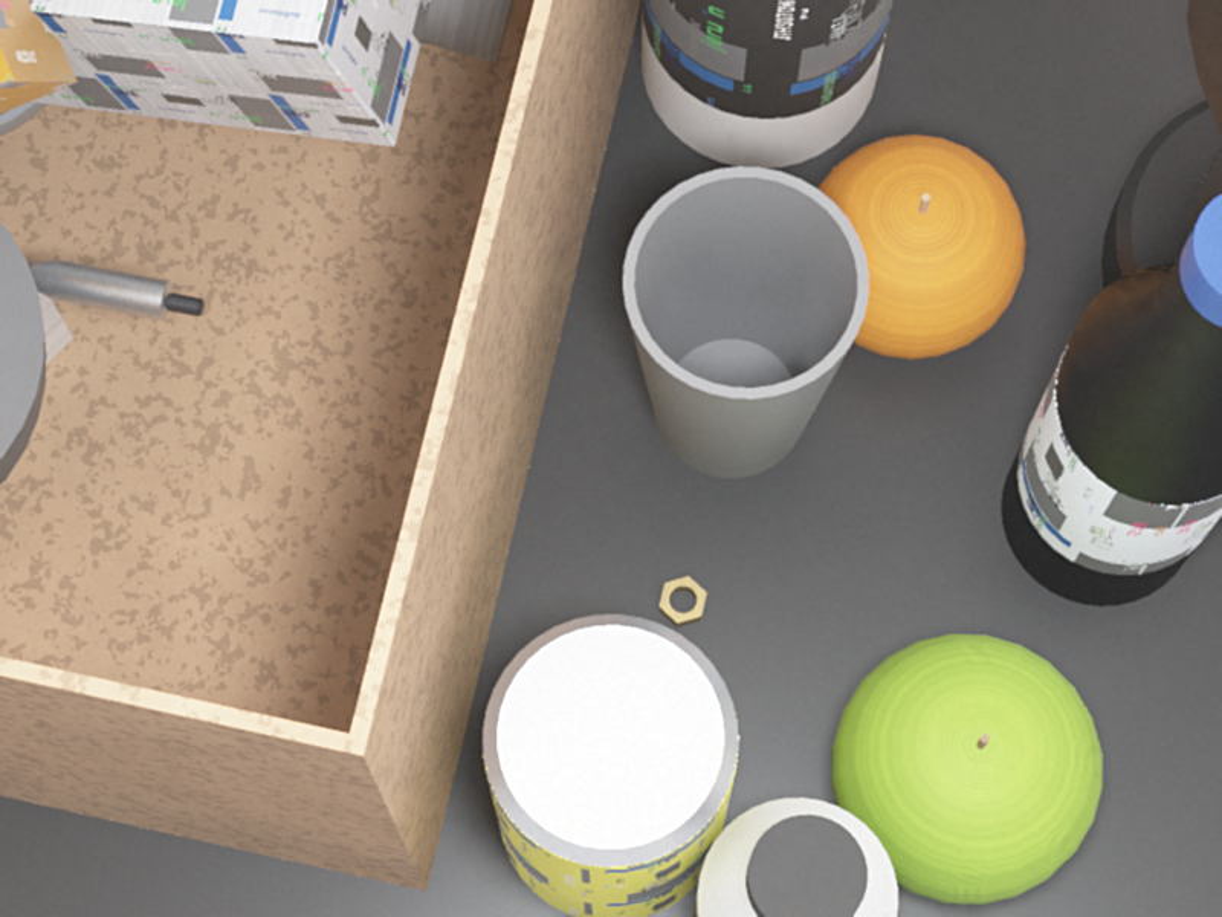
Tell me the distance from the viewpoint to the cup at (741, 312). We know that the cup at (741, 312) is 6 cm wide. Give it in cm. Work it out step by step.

Real size ≈ 6.0 cm, as given
Endpoints: (626, 256), (834, 372)
Apparent size = √((834 − 626)² + (372 − 256)²) = 238 px
Focal length ≈ 2900 px
Depth = focal length × real size / apparent size = 2900 × 6.0 / 238 = 73.1 cm
